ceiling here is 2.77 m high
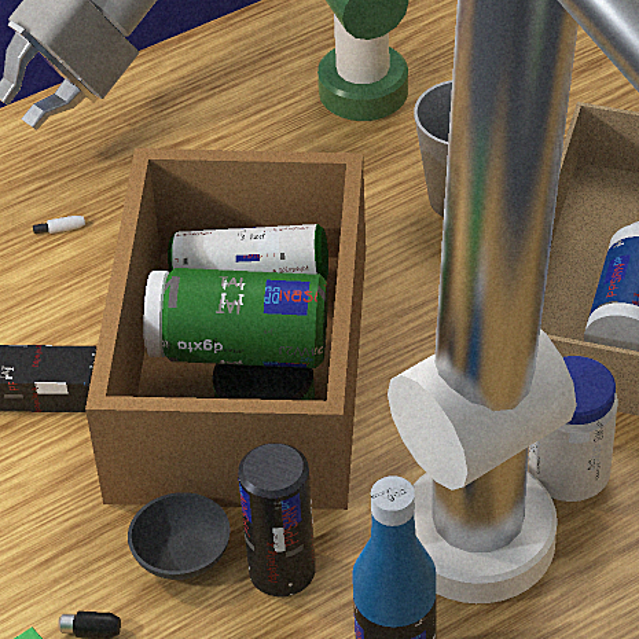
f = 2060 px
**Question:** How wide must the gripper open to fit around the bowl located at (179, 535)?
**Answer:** around 0.08 m

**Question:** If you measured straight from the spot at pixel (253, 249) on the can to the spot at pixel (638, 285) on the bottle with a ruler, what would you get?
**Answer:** around 0.33 m

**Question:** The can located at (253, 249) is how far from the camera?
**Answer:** around 1.77 m

